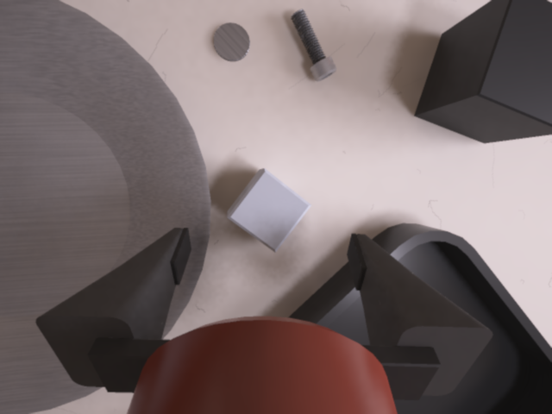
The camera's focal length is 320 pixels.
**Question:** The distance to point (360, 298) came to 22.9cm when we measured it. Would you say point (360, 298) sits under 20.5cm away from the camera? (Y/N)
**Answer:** N.

